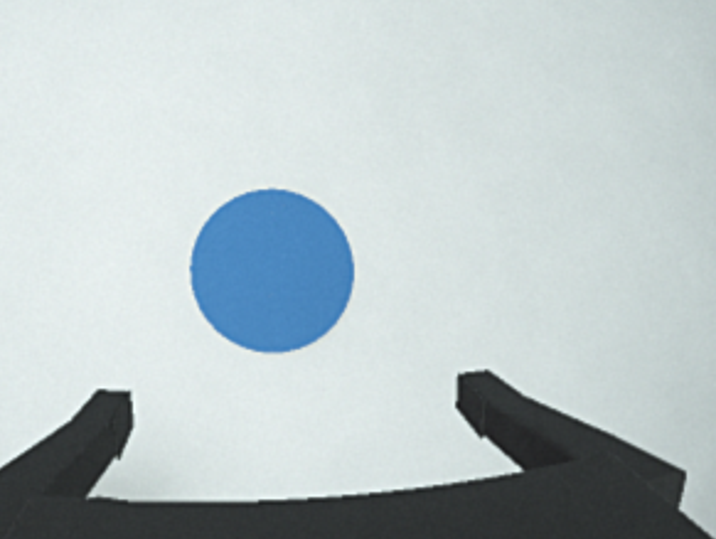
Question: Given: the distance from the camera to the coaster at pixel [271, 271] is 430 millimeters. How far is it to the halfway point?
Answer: That would be 215 millimeters.

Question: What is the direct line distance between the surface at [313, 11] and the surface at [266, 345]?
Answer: 263 millimeters

